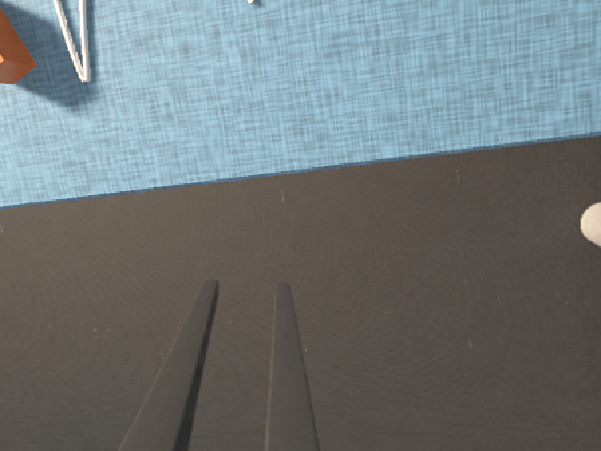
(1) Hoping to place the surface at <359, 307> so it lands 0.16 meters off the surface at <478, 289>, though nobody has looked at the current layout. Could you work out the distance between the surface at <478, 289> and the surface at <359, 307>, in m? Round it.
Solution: 0.28
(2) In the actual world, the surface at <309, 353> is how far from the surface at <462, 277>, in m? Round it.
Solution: 0.42
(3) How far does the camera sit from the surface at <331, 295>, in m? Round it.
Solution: 1.16
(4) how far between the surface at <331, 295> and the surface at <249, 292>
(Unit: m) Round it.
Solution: 0.21
